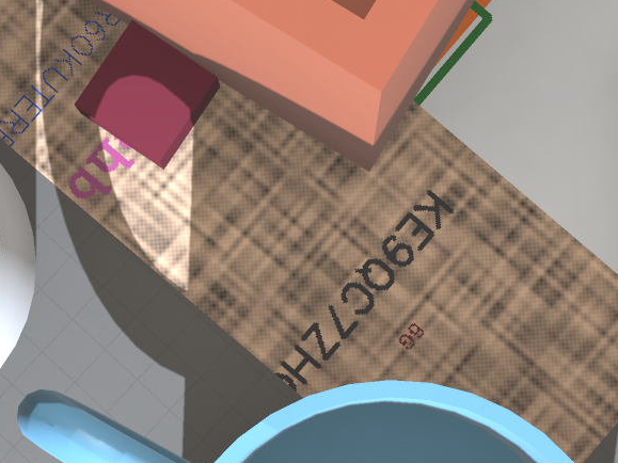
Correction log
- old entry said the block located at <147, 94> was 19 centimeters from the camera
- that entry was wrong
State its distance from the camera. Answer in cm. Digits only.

72.2

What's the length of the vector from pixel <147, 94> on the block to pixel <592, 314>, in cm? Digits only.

10

